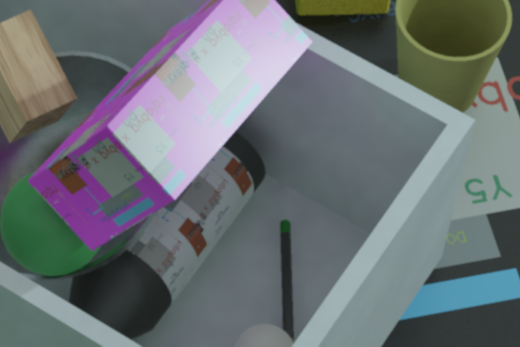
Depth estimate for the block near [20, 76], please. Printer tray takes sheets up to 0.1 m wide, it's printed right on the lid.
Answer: 1.64 m
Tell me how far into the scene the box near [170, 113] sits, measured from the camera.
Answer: 1.52 m
